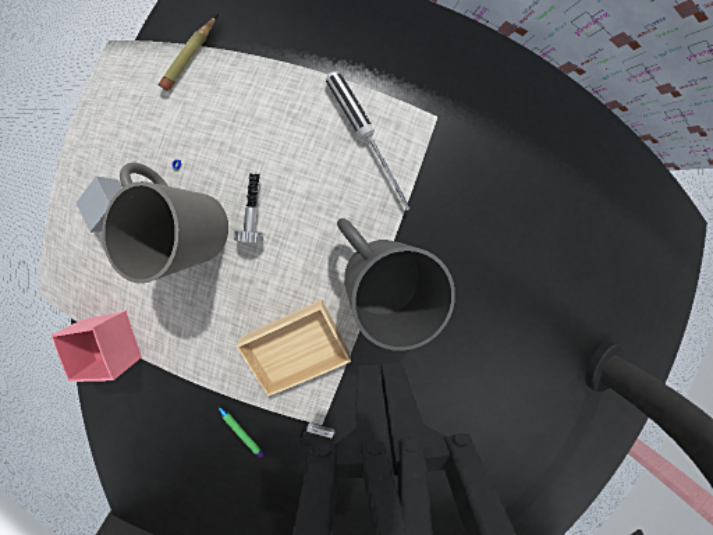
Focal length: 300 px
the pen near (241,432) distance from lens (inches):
12.5
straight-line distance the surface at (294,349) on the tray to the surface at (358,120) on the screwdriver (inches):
9.6
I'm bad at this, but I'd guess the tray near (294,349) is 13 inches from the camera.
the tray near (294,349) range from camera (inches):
12.3
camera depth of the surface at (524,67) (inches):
11.5
